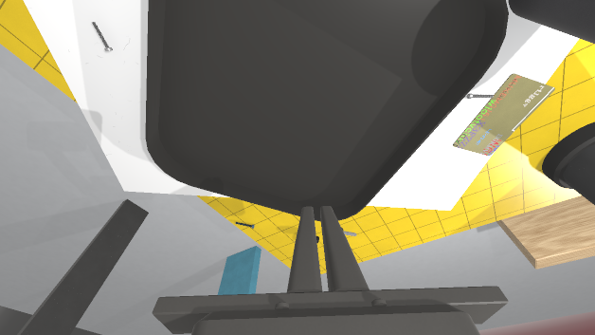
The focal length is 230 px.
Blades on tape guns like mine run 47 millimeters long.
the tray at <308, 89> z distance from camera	227 millimeters.
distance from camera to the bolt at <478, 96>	231 millimeters.
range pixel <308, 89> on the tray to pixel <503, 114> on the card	210 millimeters.
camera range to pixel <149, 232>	1841 millimeters.
